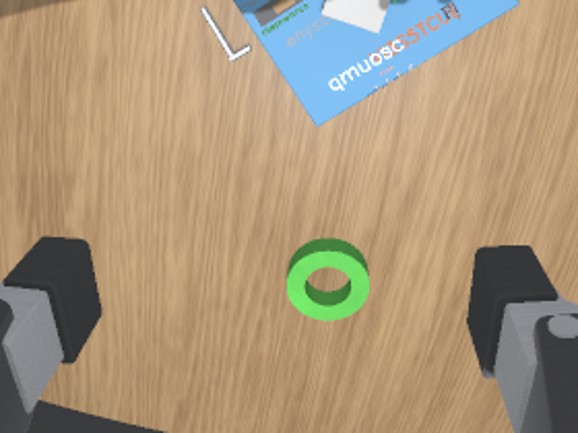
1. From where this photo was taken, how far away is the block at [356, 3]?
Roughly 305 mm
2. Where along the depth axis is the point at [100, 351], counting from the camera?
Roughly 482 mm
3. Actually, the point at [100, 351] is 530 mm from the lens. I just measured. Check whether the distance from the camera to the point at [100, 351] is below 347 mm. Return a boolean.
False
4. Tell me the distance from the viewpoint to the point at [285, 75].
Roughly 373 mm
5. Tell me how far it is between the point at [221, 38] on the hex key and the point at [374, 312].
Roughly 248 mm
